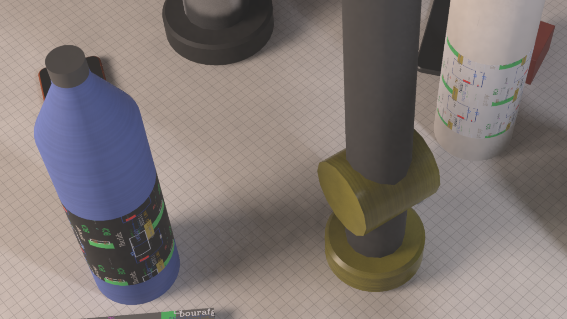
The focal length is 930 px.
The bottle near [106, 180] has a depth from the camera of 0.763 meters.
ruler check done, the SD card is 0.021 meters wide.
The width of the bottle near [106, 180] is 0.086 meters.
